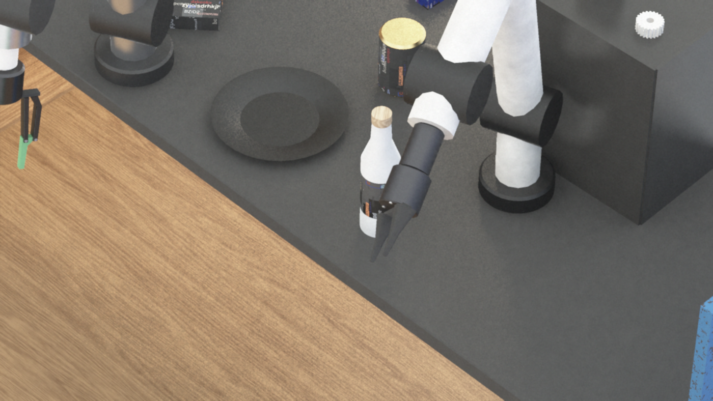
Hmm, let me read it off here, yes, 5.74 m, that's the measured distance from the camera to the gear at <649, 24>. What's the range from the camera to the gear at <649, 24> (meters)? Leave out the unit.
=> 5.74
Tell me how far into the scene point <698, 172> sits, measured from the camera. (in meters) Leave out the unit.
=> 6.04
